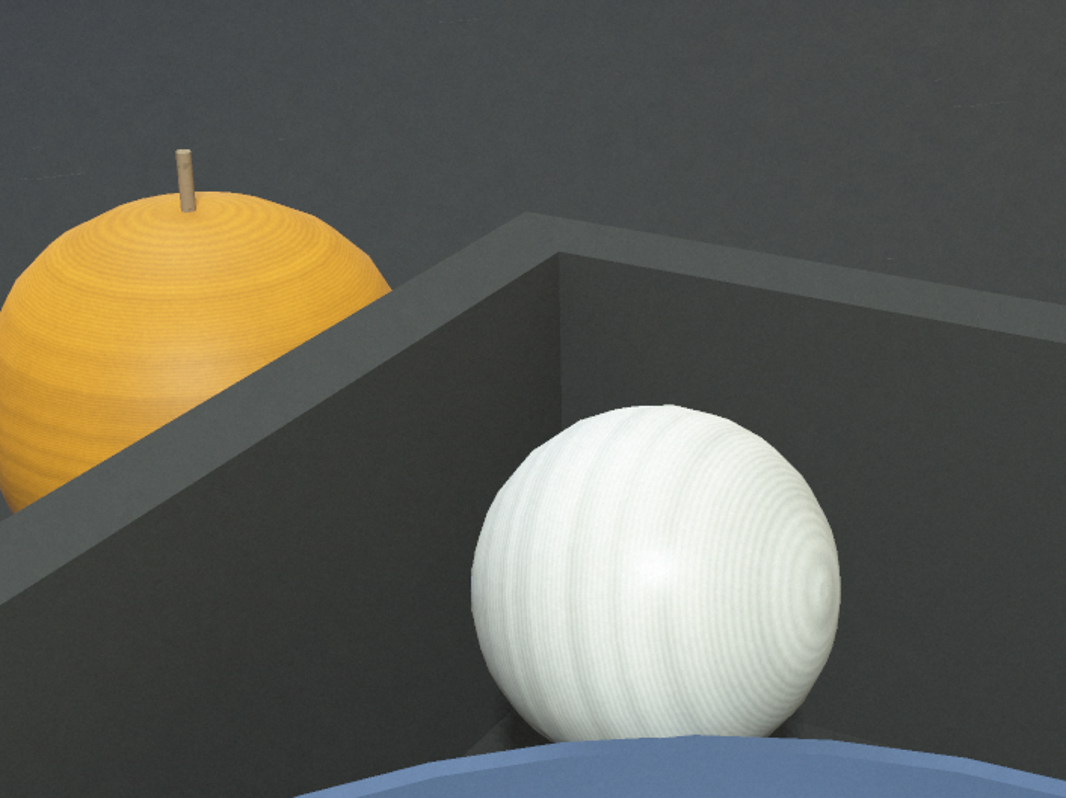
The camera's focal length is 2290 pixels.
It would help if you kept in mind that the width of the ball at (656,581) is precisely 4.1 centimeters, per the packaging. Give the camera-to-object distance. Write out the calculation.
True span = 4.1 cm (as stated)
Edge pixels: (472, 578), (839, 567)
Apparent span = sqrt((839 - 472)^2 + (578 - 567)^2) = 367 px
Distance from the camera = focal length * true span / apparent span = 2290 * 4.1 / 367 = 25.6 cm
